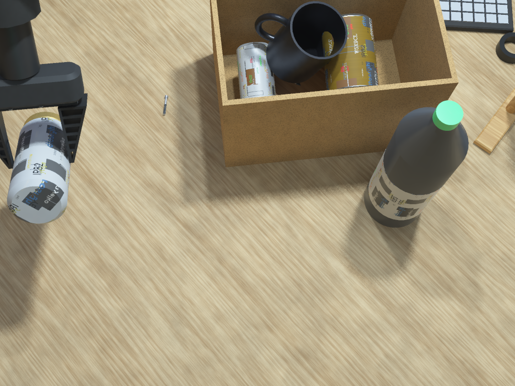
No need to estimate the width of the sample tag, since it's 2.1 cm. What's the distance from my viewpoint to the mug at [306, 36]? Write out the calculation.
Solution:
Real size ≈ 8.8 cm
Edges: (295, 11), (317, 71)
Size in pixels = √((317 - 295)² + (71 - 11)²) = 64 px
Focal length ≈ 720 px
Distance from the camera = focal length · real size / size in pixels = 720 · 8.8 / 64 = 99.0 cm
